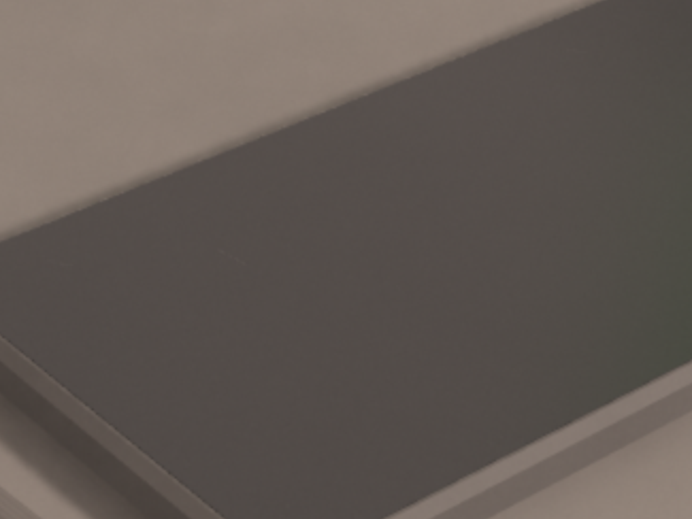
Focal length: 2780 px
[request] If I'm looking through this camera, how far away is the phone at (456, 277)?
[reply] 36.3 centimetres
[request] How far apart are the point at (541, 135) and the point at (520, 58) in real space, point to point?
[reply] 2.1 centimetres
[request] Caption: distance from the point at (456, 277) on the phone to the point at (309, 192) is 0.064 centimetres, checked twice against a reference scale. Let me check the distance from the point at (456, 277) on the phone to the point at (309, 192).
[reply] Roughly 2.6 centimetres. The 0.064 centimetres figure must have the wrong number or unit.
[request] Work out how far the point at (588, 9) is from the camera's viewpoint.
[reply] 42.4 centimetres
